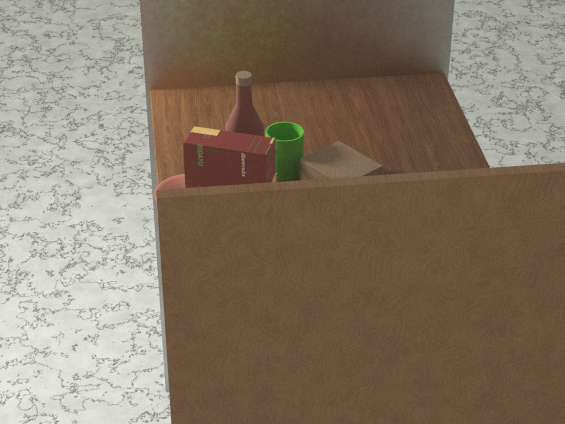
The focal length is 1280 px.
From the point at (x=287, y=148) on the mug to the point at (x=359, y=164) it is 0.15 m.
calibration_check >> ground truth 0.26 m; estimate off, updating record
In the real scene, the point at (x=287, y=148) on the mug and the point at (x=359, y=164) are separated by 0.26 m, point to point.
